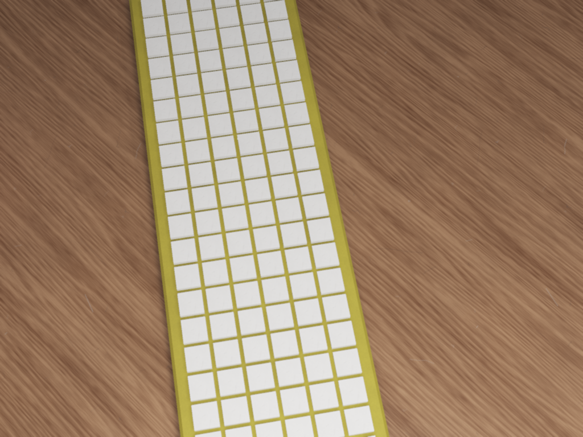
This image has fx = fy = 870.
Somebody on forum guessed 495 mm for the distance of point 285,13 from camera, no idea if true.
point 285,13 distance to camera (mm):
676
